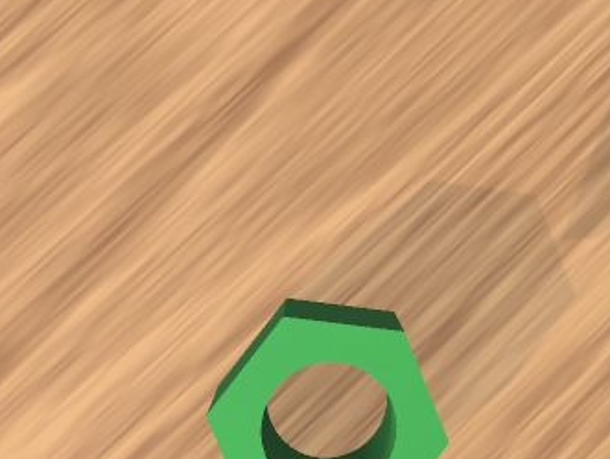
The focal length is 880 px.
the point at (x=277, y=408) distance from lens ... 153 mm
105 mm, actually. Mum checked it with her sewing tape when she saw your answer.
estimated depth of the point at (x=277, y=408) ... 105 mm
